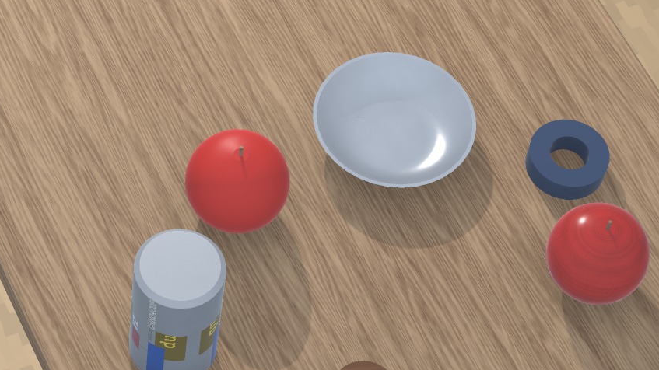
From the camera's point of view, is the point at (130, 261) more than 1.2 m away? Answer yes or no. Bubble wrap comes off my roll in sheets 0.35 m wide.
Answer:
Yes
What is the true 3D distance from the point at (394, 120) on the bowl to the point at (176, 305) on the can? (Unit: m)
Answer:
About 0.33 m
